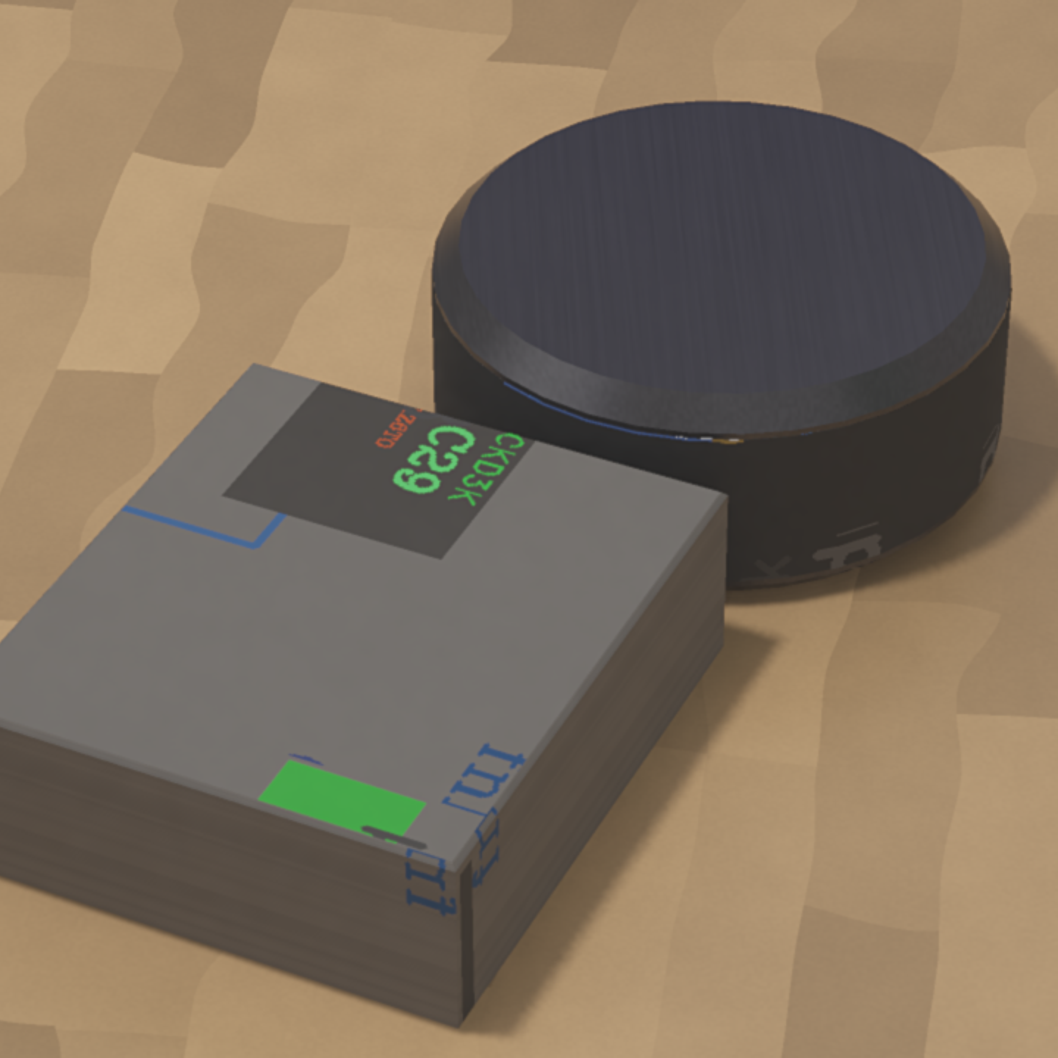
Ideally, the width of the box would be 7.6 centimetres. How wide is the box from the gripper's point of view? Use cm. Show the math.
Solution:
Distance ≈ 56.9 cm
Edge pixels: (54, 582), (634, 775)
Apparent size = √((634 - 54)² + (775 - 582)²) = 611 px
Focal length ≈ 4230 px
Real size = distance · apparent size / focal length = 56.9 · 611 / 4230 = 8.2 cm
